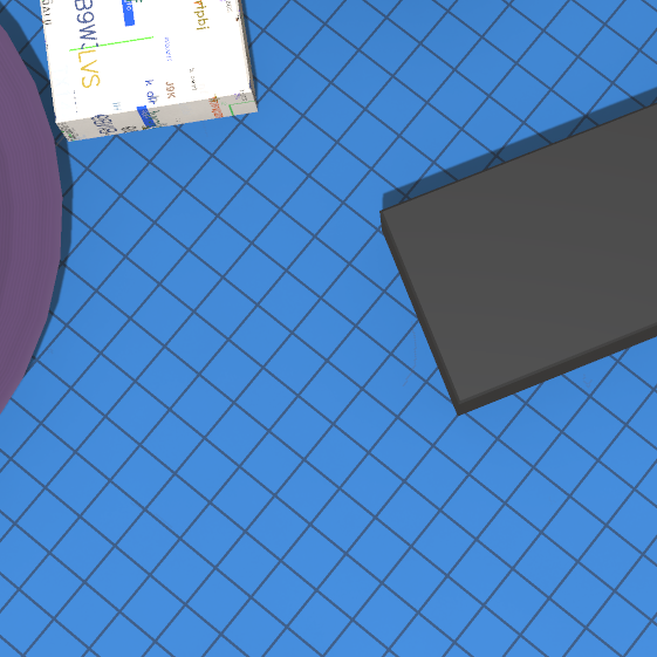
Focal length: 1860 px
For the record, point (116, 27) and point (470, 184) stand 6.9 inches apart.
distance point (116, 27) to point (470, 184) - 6.9 inches.
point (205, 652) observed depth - 32.2 inches.
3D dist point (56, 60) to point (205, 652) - 10.7 inches.
